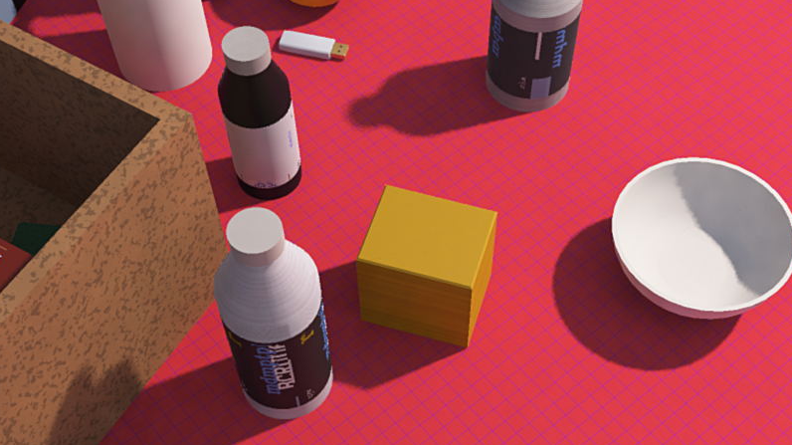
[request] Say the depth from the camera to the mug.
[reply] 79.1cm
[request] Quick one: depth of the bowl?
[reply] 80cm
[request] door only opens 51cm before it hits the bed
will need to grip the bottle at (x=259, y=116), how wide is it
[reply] 4.6cm
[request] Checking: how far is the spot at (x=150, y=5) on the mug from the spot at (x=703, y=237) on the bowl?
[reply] 42.8cm
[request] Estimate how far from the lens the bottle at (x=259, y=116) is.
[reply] 73.7cm
